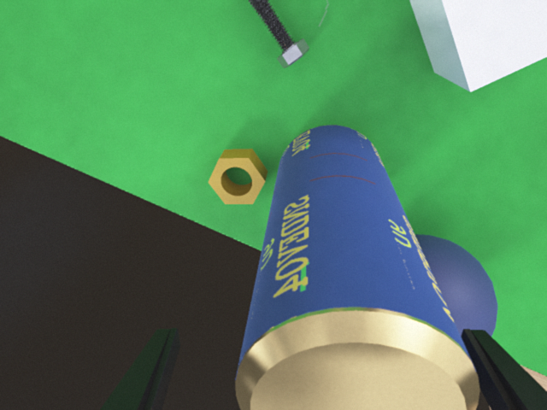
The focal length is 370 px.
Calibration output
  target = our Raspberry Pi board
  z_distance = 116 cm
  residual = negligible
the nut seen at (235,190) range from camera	20 cm
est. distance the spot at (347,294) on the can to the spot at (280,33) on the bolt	12 cm
